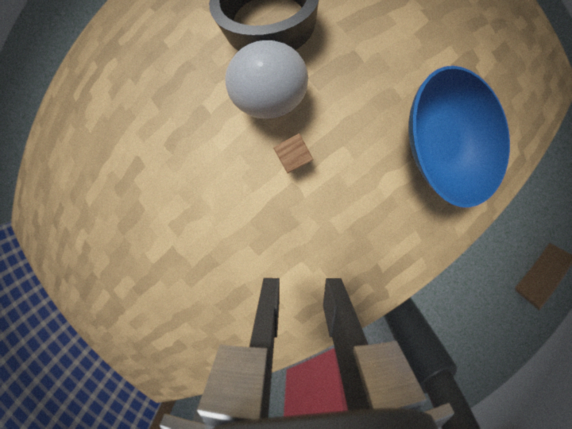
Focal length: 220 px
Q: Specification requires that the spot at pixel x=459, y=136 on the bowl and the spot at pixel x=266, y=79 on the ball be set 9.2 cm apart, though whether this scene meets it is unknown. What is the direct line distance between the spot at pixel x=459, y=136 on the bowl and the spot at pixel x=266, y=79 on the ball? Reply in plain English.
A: The direct distance between the spot at pixel x=459, y=136 on the bowl and the spot at pixel x=266, y=79 on the ball works out to 21.1 cm.
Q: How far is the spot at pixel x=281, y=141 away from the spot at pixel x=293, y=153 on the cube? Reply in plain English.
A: Going straight from the spot at pixel x=293, y=153 on the cube to the spot at pixel x=281, y=141 covers 3 cm.
